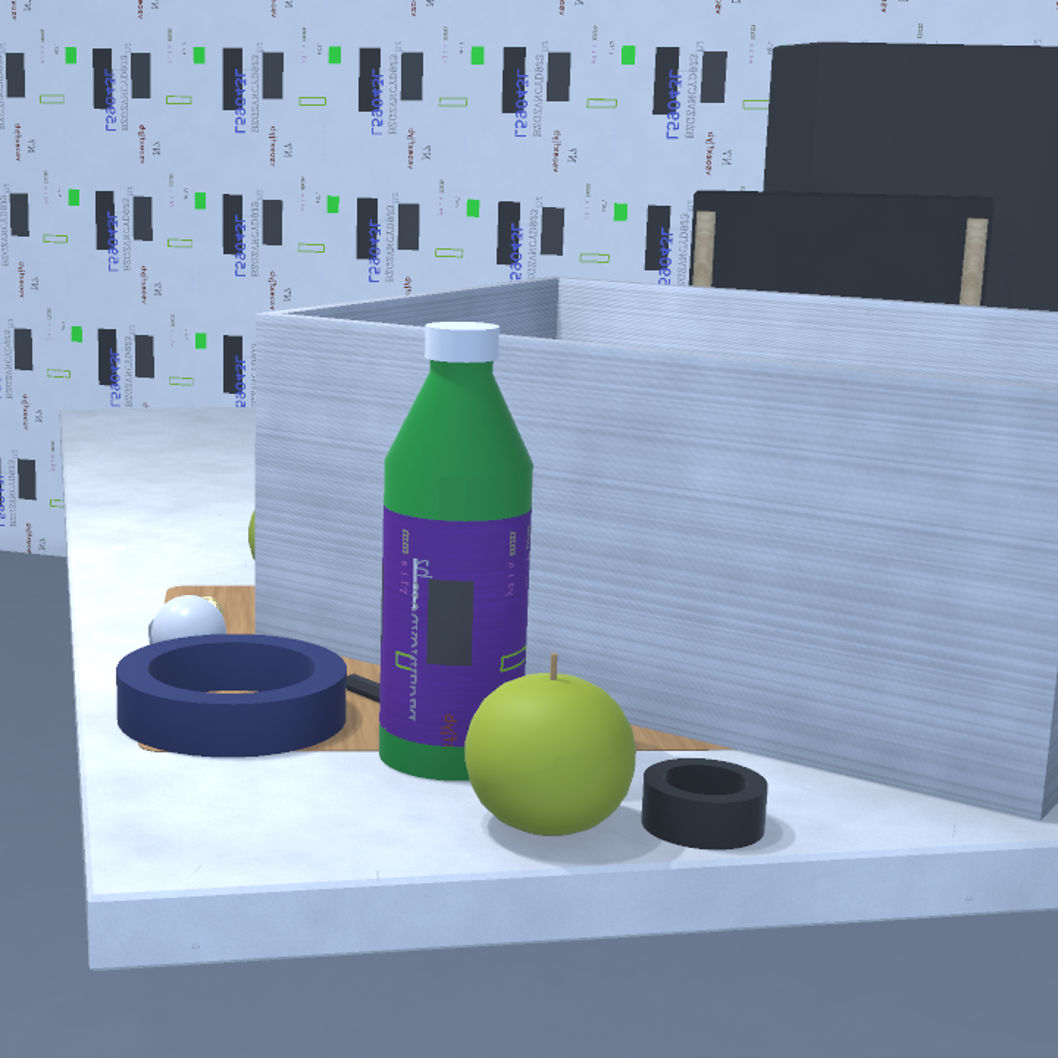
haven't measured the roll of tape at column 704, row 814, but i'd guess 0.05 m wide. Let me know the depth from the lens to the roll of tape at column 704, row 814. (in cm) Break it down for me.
Physical span ≈ 4.6 cm
Edge pixels: (642, 799), (766, 808)
Span in pixels = √((766 − 642)² + (808 − 799)²) = 124 px
Focal length ≈ 1740 px
Distance from the camera = focal length × physical span / span in pixels = 1740 × 4.6 / 124 = 64.5 cm
